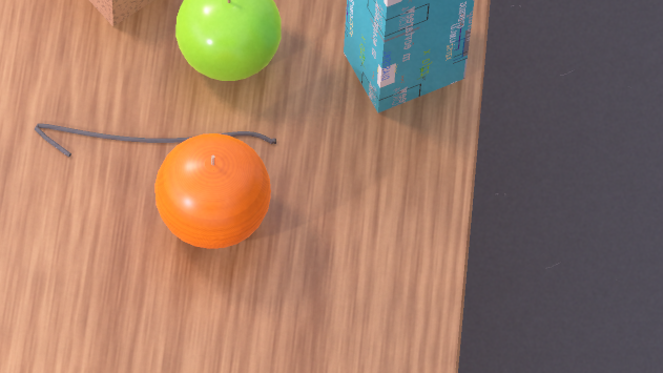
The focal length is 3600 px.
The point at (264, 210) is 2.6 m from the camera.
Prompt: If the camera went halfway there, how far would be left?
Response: 1.3 m.

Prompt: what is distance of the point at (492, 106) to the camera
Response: 3.5 m.

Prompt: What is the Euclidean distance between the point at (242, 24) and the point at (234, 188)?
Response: 0.14 m.

